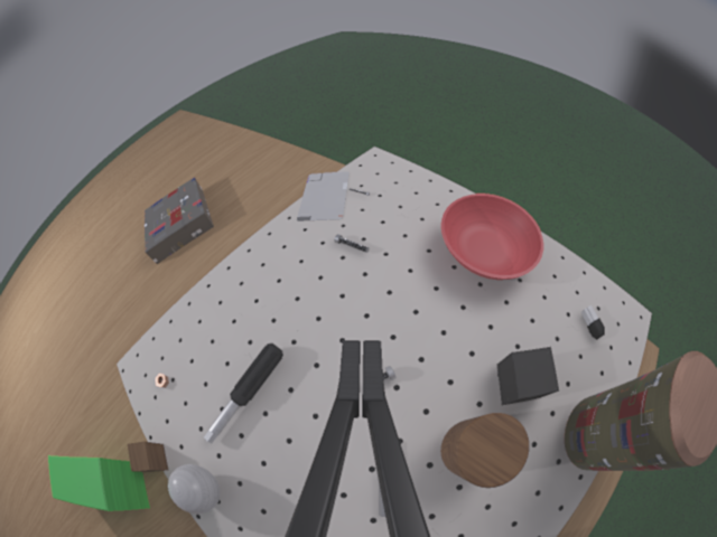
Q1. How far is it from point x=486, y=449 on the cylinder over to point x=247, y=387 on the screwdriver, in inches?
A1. Roughly 7 inches.

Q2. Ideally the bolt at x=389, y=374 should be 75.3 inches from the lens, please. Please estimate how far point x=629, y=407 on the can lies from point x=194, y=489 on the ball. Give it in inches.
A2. Straight line: 11.4 inches.

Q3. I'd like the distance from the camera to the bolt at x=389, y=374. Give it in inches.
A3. 8 inches from the camera.

